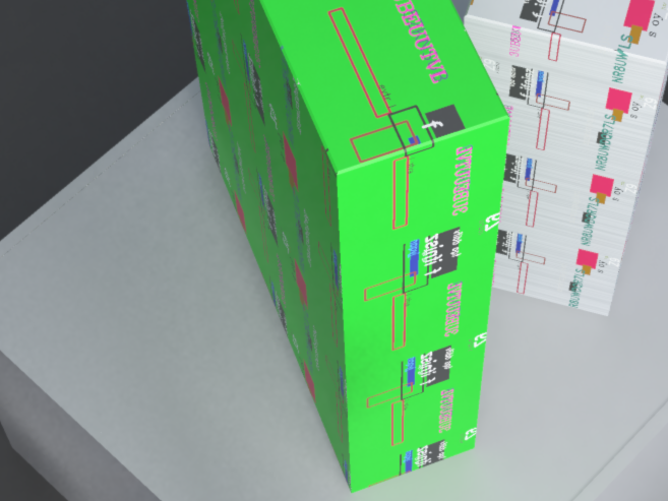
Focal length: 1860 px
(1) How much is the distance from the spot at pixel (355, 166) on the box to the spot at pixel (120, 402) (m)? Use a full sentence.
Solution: The Euclidean distance from the spot at pixel (355, 166) on the box to the spot at pixel (120, 402) measures 0.3m.
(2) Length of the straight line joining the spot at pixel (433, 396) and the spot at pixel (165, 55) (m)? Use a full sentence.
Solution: The straight-line distance between the spot at pixel (433, 396) and the spot at pixel (165, 55) is 0.46m.
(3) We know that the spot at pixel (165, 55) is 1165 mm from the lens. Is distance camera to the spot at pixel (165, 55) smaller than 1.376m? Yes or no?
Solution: yes
